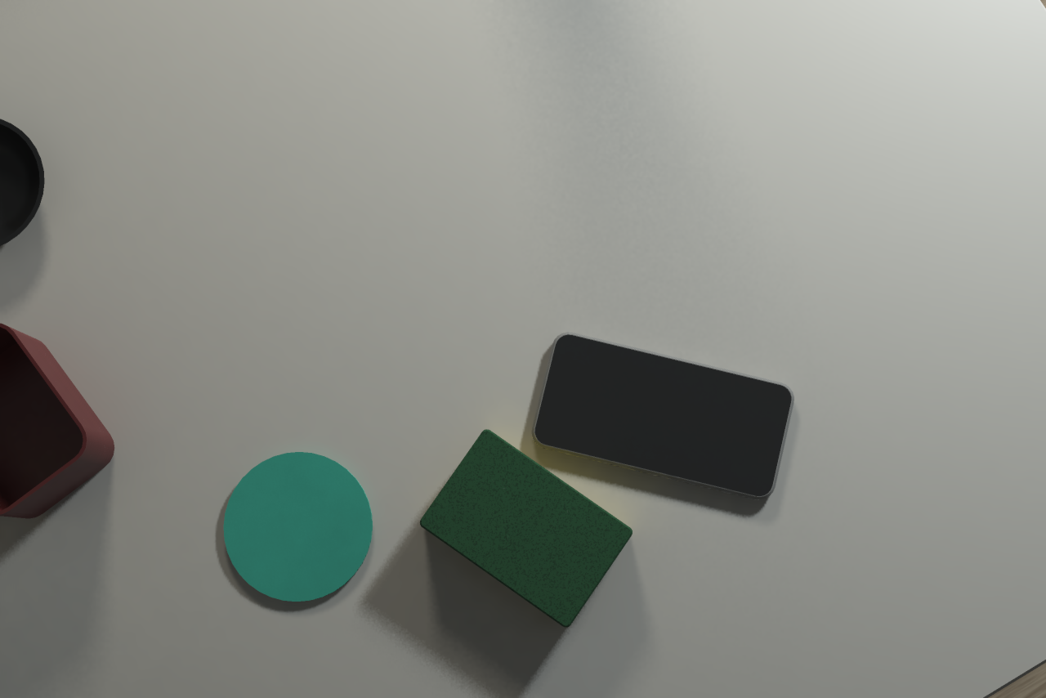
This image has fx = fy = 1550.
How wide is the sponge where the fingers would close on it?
6.8 cm
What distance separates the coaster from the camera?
93.7 cm
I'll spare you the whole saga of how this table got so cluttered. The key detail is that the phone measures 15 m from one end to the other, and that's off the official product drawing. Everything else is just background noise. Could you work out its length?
It looks closer to 15 cm, so I'd double-check that 15 m.
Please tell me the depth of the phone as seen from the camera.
93.9 cm
